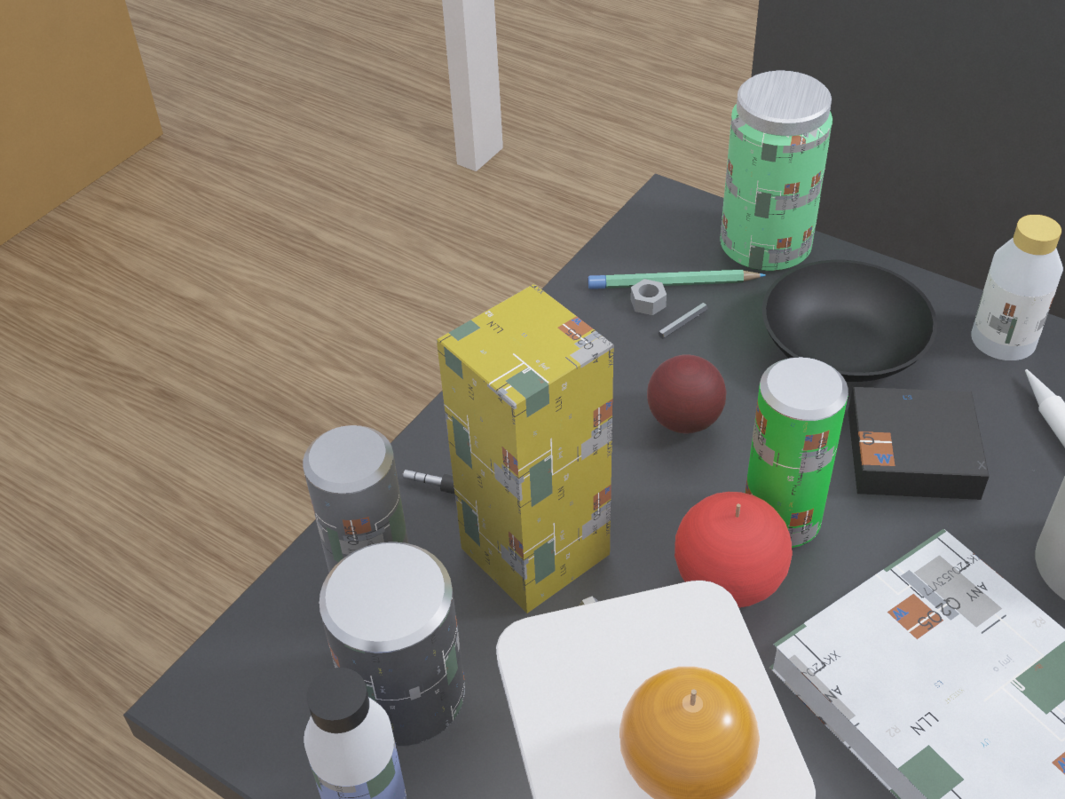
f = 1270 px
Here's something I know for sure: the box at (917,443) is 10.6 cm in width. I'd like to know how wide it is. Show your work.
True size = 10.6 cm (given)
There's nothing to calculate: the width is 10.6 cm.
